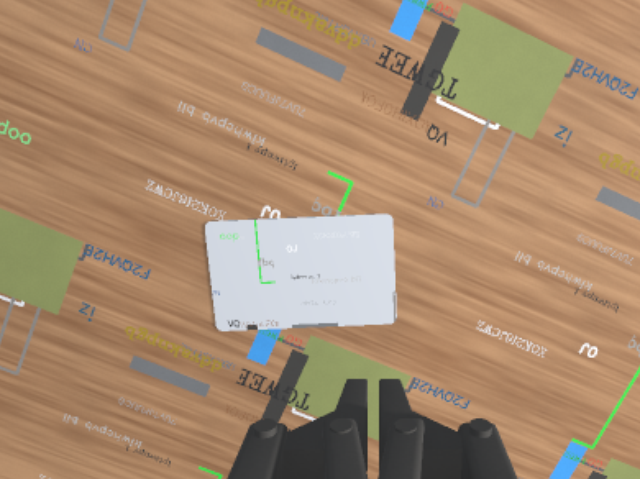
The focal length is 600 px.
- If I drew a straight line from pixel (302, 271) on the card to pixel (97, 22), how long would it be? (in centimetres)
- 13.8 cm
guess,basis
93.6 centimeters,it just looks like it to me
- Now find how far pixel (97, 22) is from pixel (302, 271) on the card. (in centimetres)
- 13.8 cm
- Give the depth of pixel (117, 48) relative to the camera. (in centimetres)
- 26.3 cm
